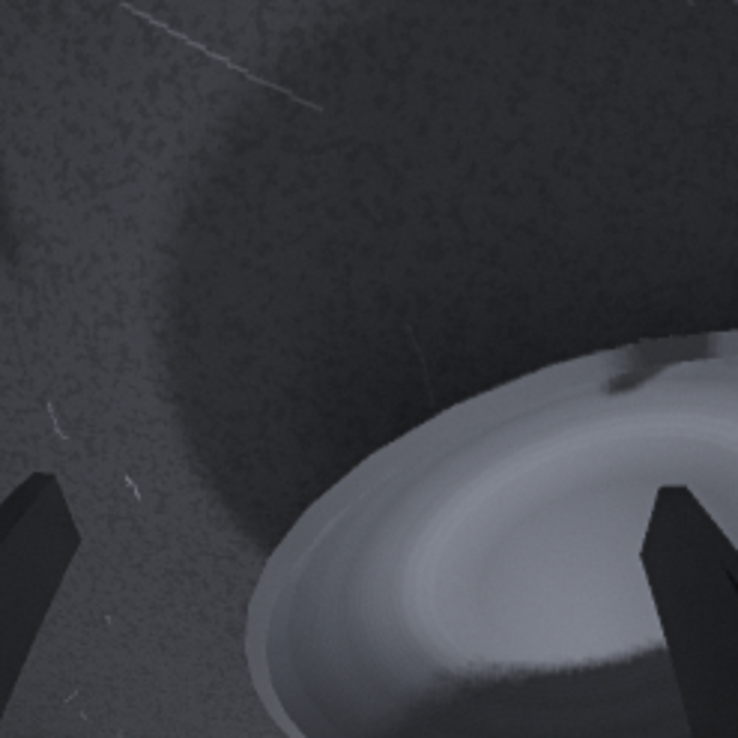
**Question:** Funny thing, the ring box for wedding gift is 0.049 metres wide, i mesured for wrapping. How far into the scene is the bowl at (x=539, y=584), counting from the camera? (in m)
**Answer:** About 0.104 metres.

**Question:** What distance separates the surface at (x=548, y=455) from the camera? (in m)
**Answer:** Somewhere near 0.089 metres.

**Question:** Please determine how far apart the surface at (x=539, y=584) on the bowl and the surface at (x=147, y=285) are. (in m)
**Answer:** It's about 0.08 metres.

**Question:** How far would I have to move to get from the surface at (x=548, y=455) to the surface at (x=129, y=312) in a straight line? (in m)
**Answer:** The distance is about 0.064 metres.

